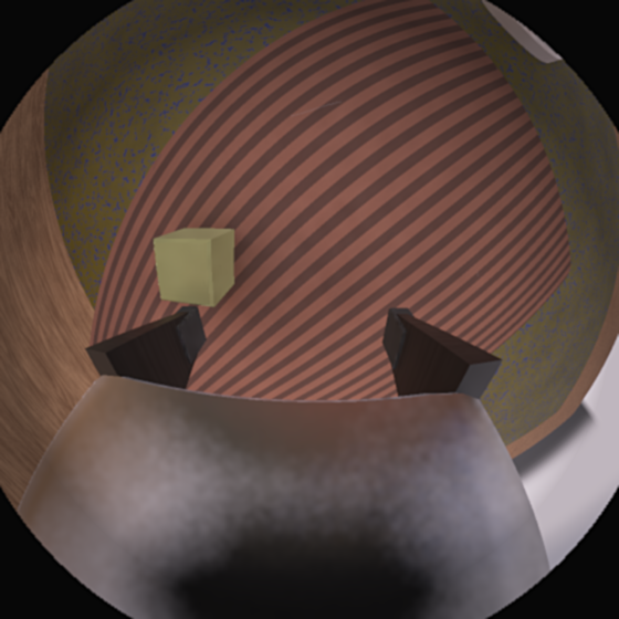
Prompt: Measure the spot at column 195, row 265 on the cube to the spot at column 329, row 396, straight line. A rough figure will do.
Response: about 14cm

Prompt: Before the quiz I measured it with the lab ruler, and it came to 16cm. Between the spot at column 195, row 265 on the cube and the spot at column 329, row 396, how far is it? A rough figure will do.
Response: 16cm

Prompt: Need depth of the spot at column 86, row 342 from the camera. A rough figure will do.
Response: about 39cm

